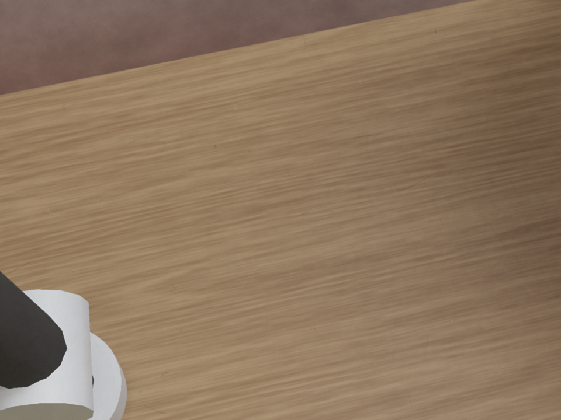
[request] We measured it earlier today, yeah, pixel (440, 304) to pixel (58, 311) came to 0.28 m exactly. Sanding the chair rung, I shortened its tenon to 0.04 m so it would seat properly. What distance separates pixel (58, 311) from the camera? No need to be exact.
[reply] That's 0.62 m.
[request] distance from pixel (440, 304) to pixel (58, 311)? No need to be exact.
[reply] 0.28 m, going by the figure you gave.
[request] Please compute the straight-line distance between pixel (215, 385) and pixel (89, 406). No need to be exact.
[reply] 0.12 m
